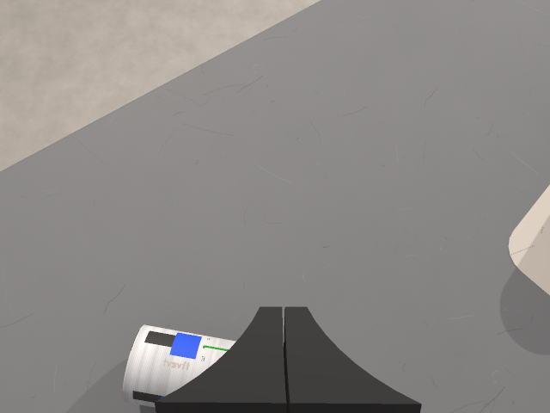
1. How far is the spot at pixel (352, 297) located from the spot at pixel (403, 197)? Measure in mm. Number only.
50
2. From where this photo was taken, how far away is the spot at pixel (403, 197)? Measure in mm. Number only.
211
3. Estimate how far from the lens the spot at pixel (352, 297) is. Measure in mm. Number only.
196
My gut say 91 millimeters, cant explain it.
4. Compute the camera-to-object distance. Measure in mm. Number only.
196
